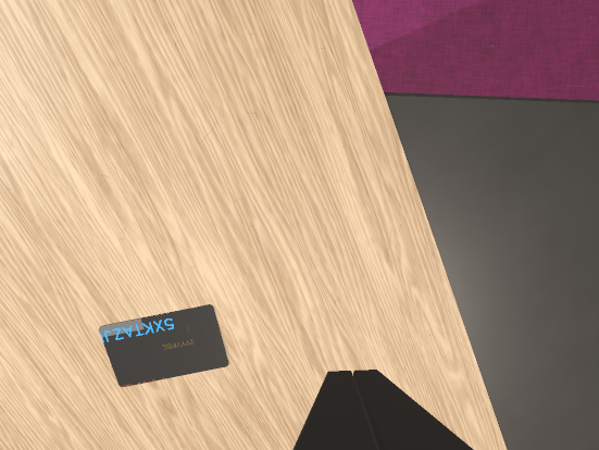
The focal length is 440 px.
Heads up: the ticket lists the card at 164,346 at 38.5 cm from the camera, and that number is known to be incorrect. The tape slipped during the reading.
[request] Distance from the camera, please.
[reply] 33.4 cm
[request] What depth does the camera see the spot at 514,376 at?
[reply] 36.3 cm
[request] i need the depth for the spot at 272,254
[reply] 32 cm
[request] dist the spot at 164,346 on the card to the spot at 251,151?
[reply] 16.1 cm
